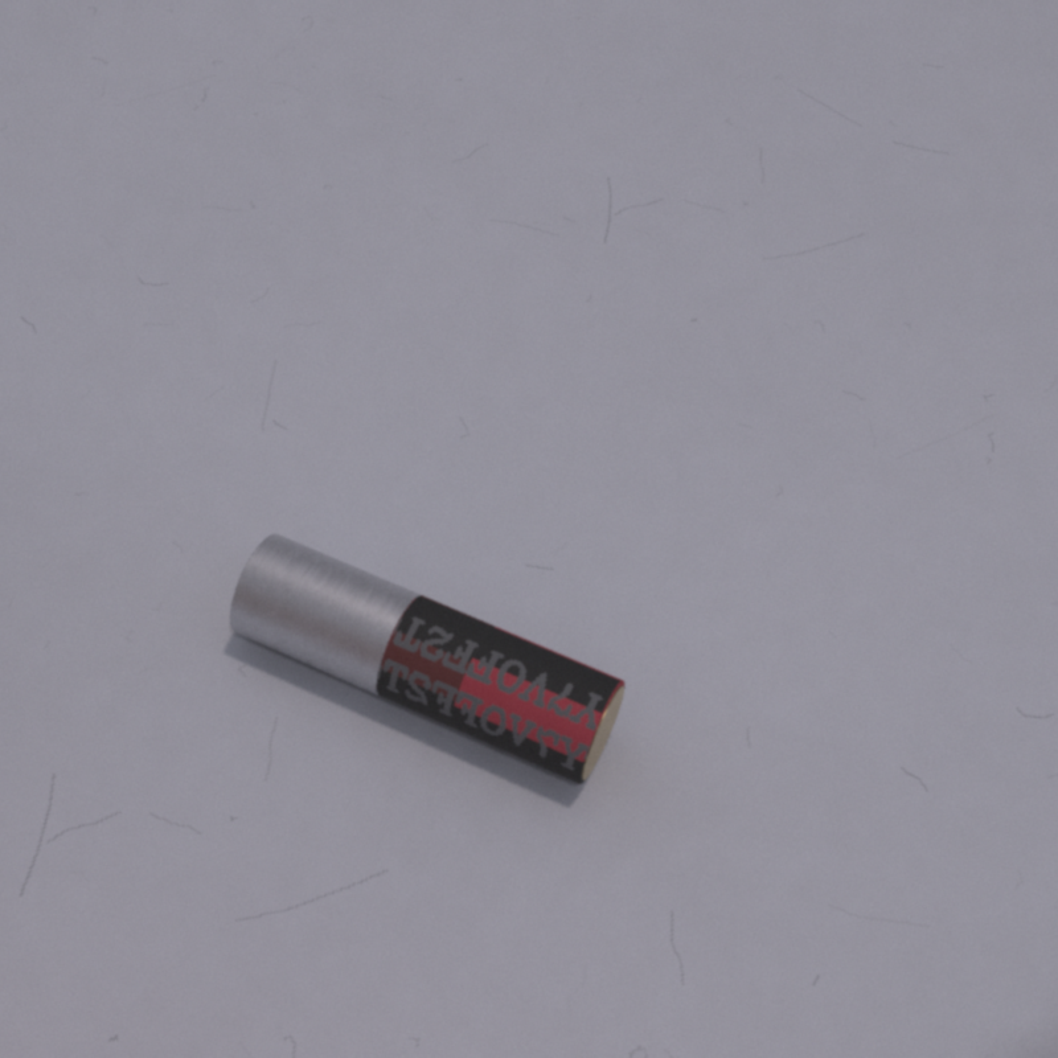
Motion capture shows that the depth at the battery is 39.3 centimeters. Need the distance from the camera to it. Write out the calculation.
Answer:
Depth = 39.3 cm, as given
No estimate is needed, so the answer is 39.3 cm.
